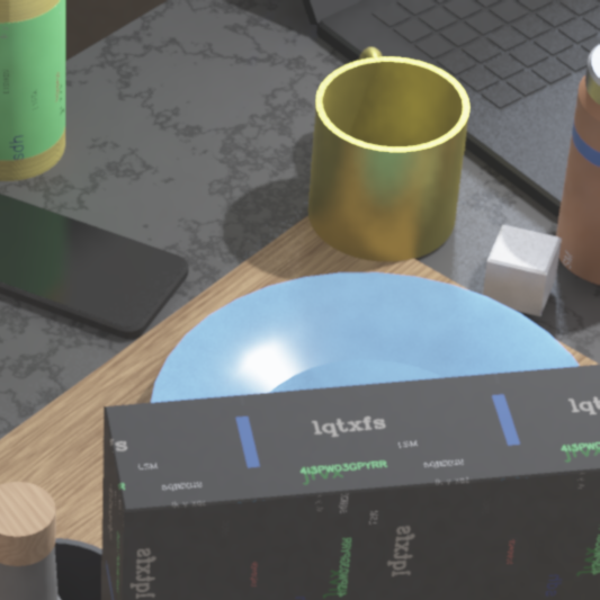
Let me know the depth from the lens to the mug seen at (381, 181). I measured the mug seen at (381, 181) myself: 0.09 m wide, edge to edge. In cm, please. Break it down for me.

Actual size = 9.0 cm (your figure)
Edges: (313, 147), (461, 164)
Size in pixels = √((461 − 313)² + (164 − 147)²) = 149 px
Focal length ≈ 3020 px
Depth = focal length × actual size ÷ size in pixels = 3020 × 9.0 ÷ 149 = 182.4 cm
